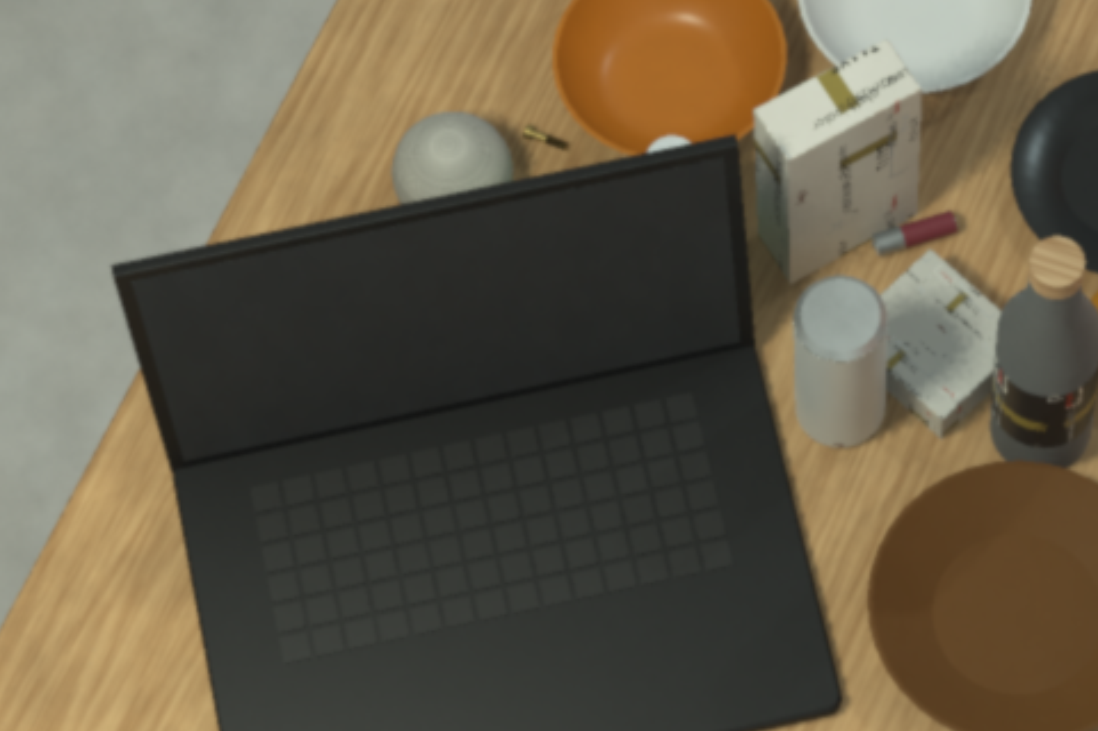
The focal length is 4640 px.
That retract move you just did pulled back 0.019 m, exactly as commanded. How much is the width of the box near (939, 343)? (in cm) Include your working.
Depth ≈ 272.3 cm
Edge pixels: (881, 294), (990, 392)
Size in the image = √((990 - 881)² + (392 - 294)²) = 147 px
True size = depth · size in the image / focal length = 272.3 · 147 / 4640 = 8.6 cm
